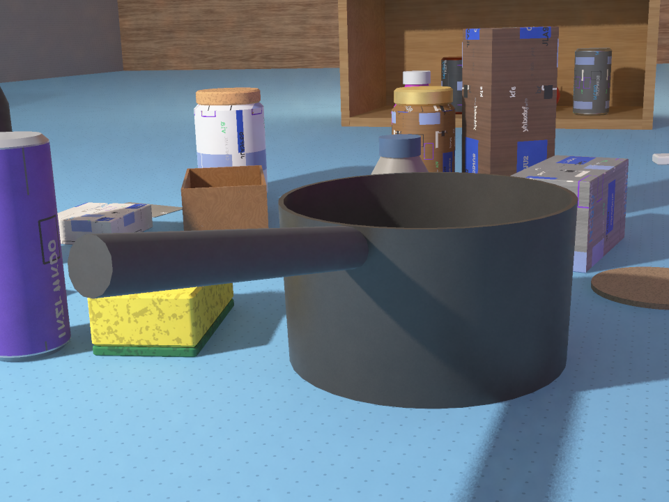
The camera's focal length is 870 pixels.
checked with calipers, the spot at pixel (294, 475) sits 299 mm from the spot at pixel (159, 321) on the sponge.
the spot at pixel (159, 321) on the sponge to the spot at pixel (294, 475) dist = 299 mm
